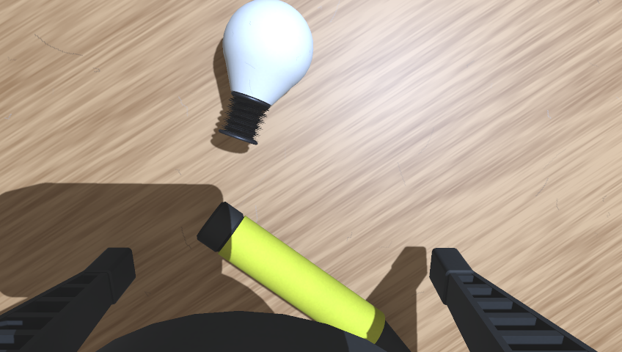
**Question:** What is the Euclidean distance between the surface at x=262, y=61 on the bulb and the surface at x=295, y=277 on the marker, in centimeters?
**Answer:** roughly 7.1 cm

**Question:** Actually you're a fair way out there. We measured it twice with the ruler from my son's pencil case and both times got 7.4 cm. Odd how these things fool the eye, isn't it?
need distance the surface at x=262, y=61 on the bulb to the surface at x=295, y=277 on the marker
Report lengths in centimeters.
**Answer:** 7.4 cm

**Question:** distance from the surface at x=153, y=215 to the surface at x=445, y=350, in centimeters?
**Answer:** roughly 13 cm

